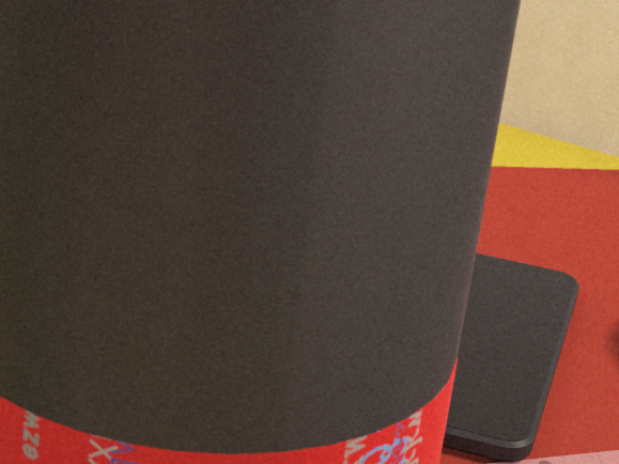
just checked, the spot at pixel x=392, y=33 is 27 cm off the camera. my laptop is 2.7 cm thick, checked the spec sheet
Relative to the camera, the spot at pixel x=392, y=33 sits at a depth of 27 cm.
